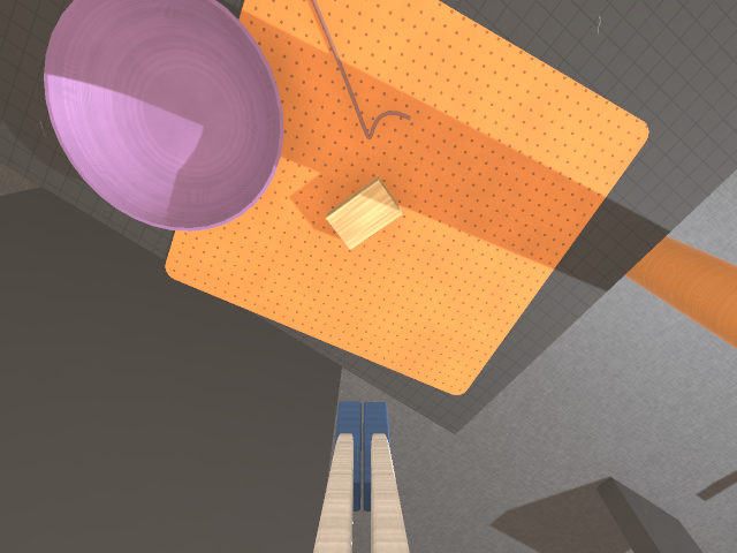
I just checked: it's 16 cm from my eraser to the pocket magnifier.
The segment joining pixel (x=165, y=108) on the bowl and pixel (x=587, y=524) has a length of 196 cm.
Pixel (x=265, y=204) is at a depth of 38 cm.
